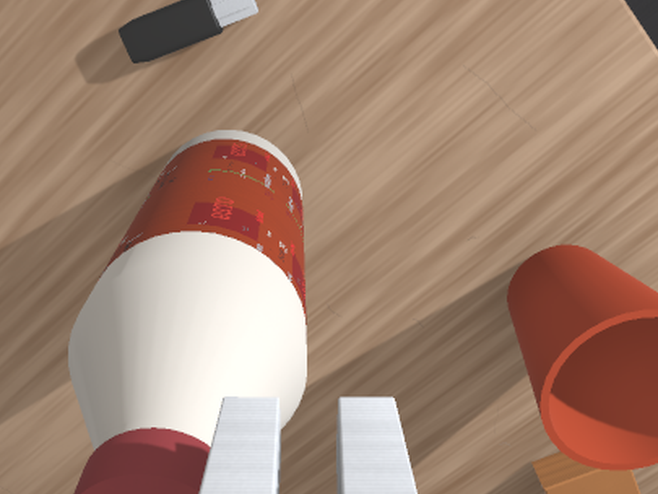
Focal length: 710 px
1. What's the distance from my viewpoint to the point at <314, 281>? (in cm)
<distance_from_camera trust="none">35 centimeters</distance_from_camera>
Estimated at 31.6 cm.
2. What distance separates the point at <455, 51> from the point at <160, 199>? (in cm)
Roughly 13.4 cm in a straight line.
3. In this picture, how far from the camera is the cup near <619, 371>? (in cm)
Around 29.8 cm.
